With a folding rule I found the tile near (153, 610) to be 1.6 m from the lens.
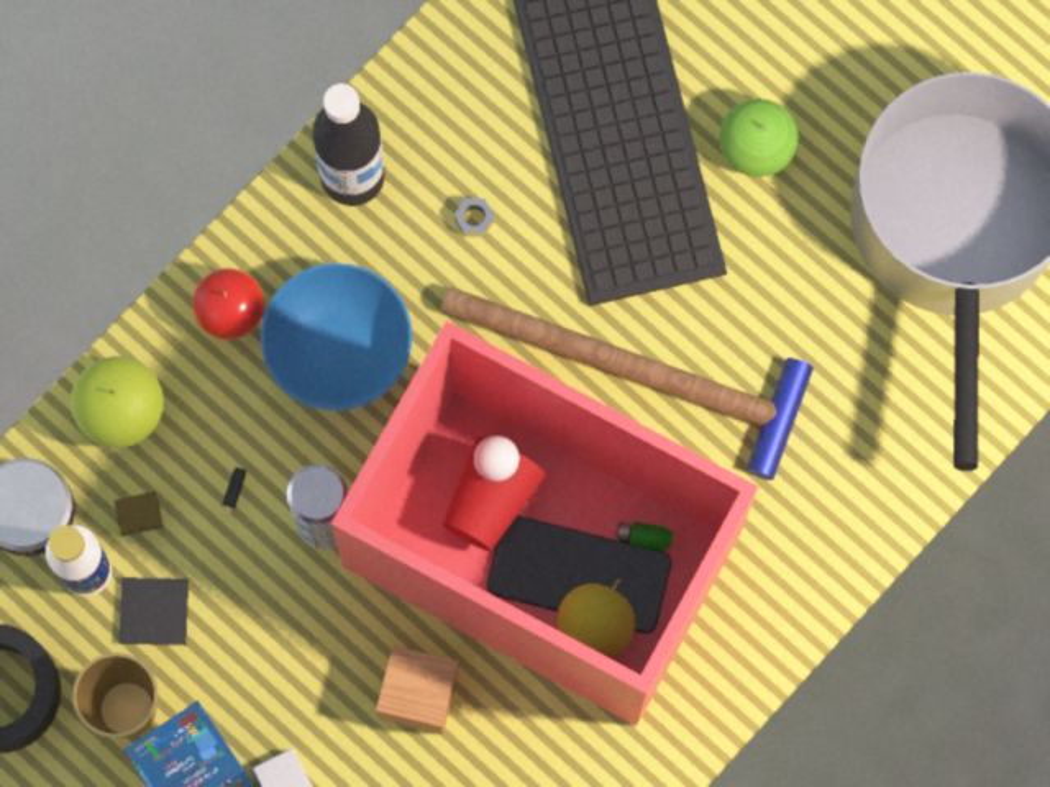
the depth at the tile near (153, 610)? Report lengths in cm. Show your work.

Distance from the camera ≈ 160.0 cm (as stated)
So the depth is 160.0 cm.
